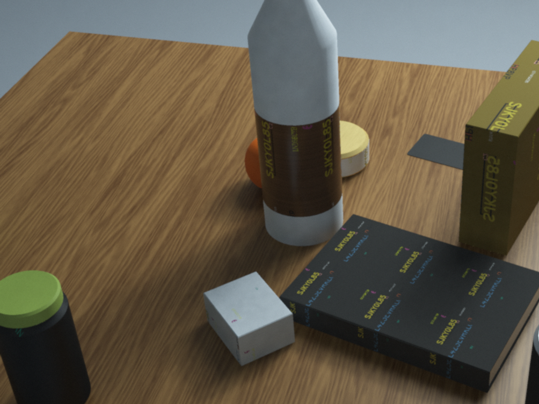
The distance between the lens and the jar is 79.3 centimetres.
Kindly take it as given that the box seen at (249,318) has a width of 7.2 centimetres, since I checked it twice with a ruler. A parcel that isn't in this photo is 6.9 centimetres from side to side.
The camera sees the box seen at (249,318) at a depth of 90 centimetres.
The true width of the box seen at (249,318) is 7.2 centimetres.
